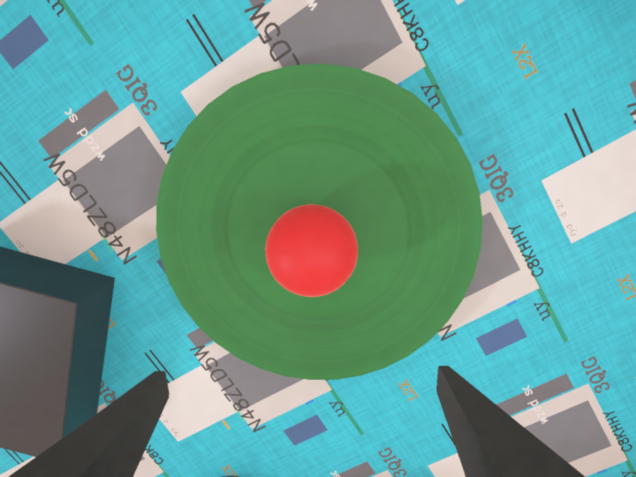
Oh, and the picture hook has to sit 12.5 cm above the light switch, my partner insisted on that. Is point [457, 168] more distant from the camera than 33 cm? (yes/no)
No
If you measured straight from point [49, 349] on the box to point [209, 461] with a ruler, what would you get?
They're about 19.1 cm apart.
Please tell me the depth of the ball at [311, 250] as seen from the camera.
The ball at [311, 250] sits about 25.3 cm away.
